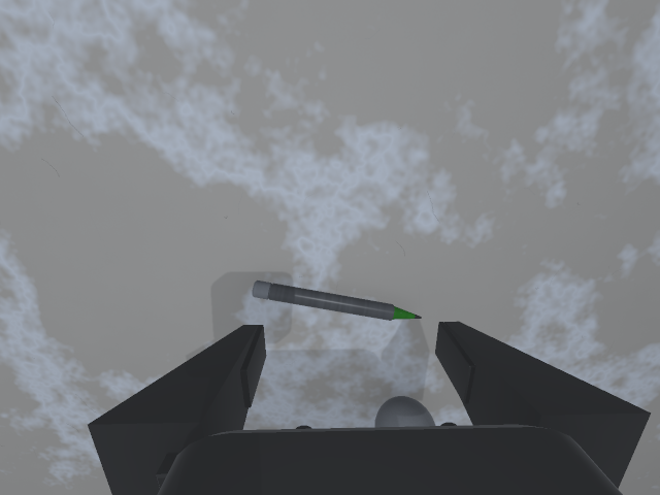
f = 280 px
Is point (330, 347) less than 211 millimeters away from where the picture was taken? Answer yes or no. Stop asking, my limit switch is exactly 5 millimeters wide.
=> Yes.
